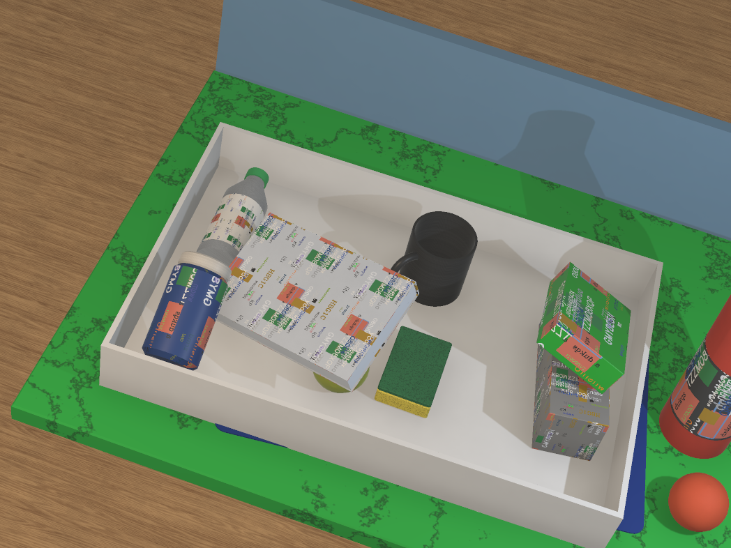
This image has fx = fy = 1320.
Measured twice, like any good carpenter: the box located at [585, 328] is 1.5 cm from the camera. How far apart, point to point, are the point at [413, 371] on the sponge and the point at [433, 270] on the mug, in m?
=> 0.14 m
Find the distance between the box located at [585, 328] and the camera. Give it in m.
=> 1.5 cm can't be right. It looks like about 1.51 m.
